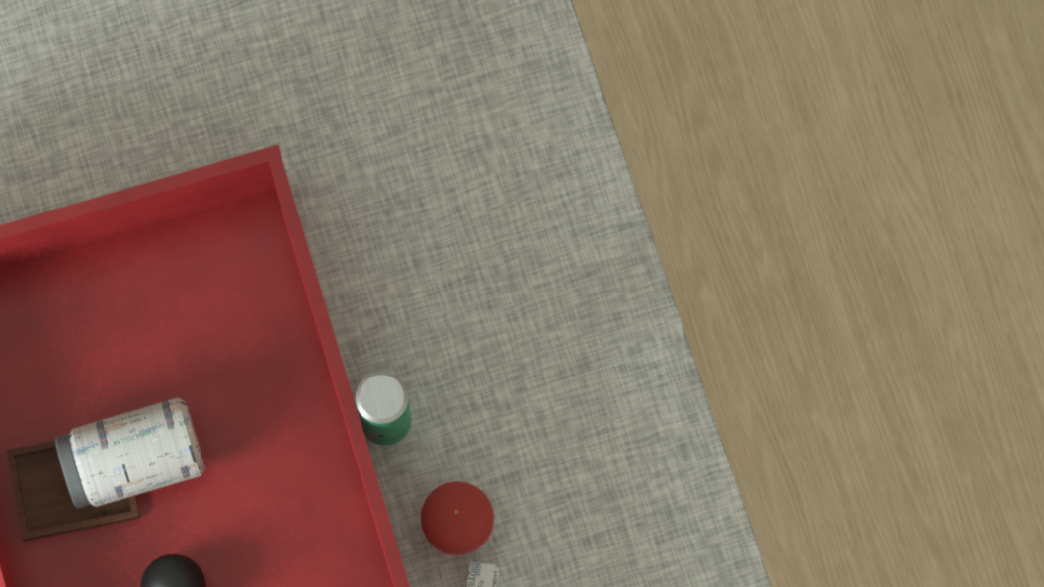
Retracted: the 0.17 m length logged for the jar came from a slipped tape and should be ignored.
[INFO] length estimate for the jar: 0.14 m.
